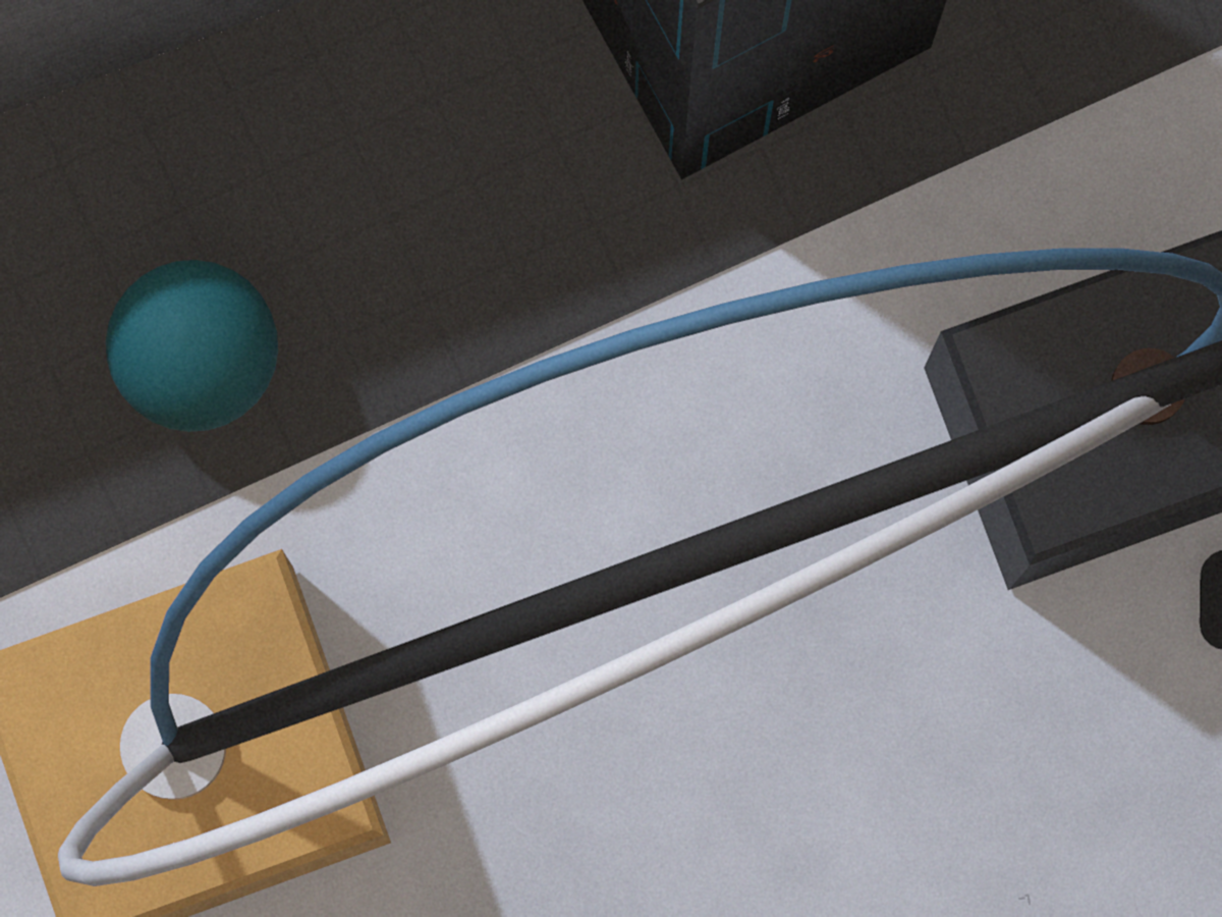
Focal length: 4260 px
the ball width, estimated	1.7in
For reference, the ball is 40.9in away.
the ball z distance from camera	40.9in
